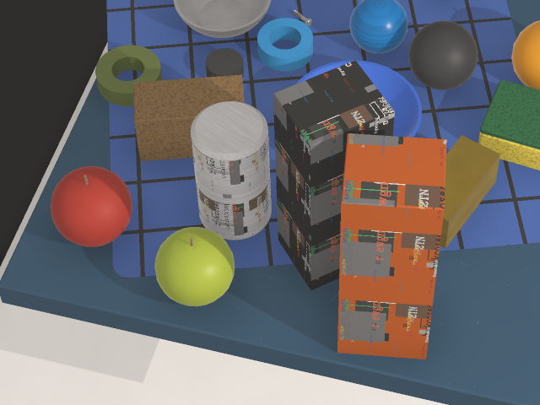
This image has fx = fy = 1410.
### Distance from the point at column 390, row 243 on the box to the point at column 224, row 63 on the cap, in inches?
15.1 inches

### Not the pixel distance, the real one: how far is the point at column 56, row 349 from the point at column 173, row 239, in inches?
32.6 inches

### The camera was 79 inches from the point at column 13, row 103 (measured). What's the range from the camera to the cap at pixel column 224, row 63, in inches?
54.7 inches

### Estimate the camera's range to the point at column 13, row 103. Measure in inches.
79 inches

